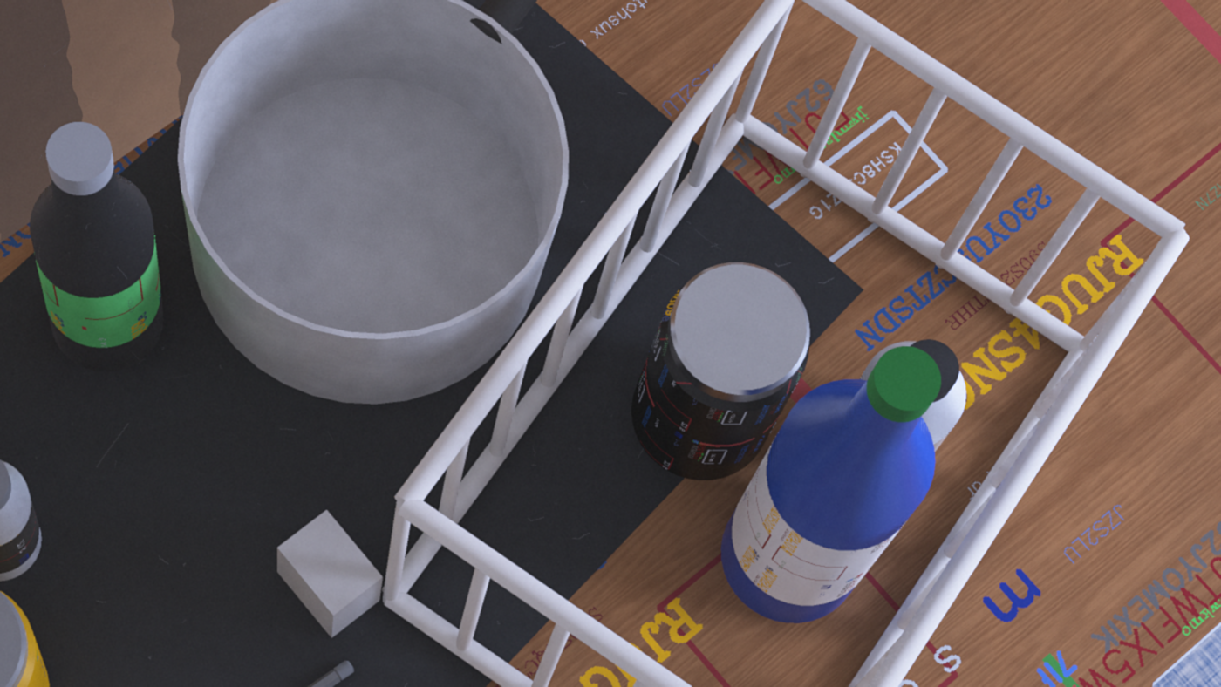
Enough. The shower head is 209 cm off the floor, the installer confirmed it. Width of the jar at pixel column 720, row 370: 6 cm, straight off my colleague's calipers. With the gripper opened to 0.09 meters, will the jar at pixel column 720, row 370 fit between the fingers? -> yes
